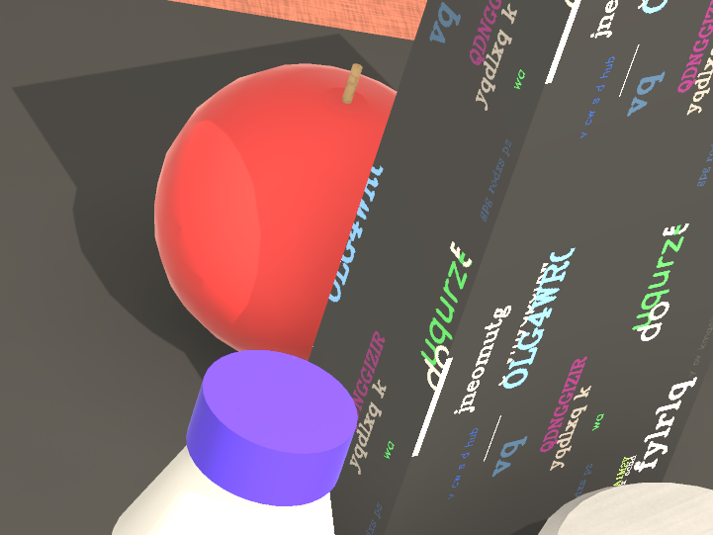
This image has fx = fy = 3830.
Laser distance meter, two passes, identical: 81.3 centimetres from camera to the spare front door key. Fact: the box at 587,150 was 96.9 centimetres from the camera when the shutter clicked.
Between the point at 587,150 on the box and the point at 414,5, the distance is 230.6 centimetres.
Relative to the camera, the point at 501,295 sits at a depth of 98.7 centimetres.
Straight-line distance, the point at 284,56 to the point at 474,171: 28.1 centimetres.
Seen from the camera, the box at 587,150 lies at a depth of 96.9 centimetres.
